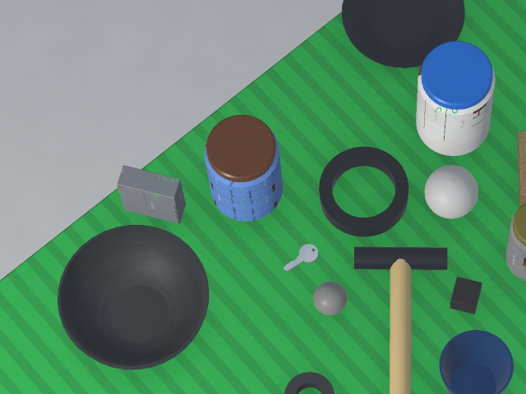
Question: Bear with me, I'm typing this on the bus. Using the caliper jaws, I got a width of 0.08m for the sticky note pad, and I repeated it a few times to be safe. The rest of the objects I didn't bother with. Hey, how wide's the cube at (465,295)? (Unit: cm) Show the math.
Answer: Depth ≈ 257.7 cm
Endpoints: (453, 292), (479, 298)
Size in the image = √((479 − 453)² + (298 − 292)²) = 27 px
Focal length ≈ 2210 px
Physical size = depth × size in the image ÷ focal length = 257.7 × 27 ÷ 2210 = 3.1 cm
